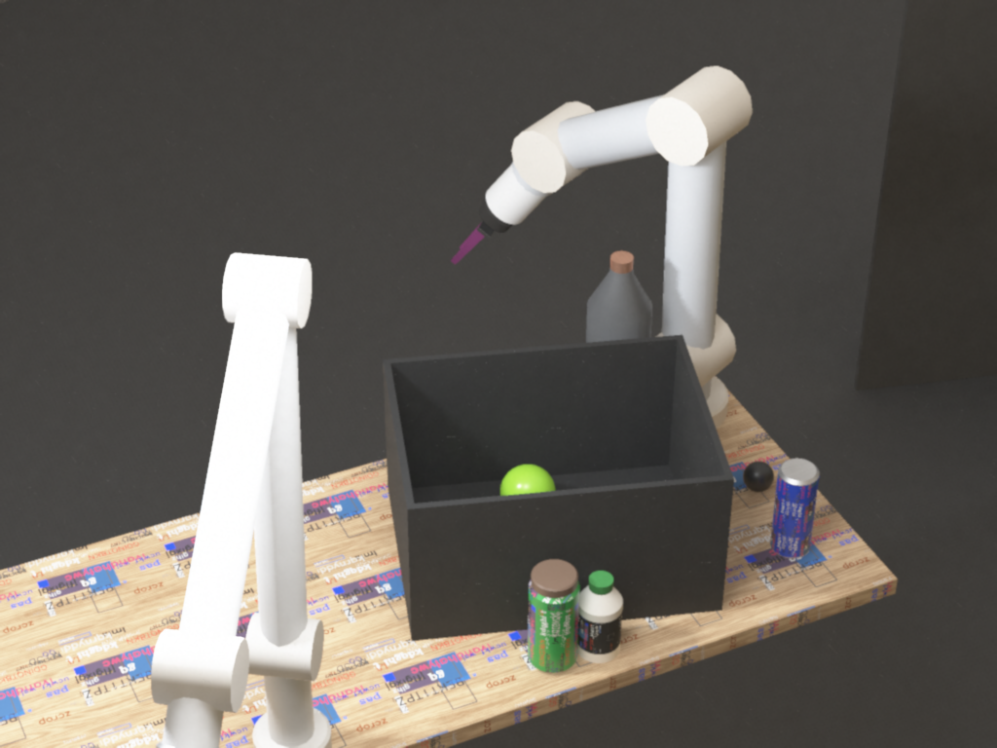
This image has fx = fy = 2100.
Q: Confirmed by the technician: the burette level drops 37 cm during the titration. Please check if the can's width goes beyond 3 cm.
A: Yes
